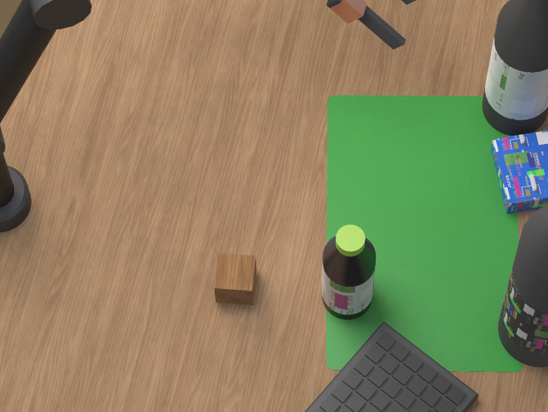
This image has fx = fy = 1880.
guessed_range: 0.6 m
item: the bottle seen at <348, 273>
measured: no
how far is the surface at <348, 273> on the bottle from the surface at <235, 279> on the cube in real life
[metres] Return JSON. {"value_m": 0.15}
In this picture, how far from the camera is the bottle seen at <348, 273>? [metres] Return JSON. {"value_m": 1.95}
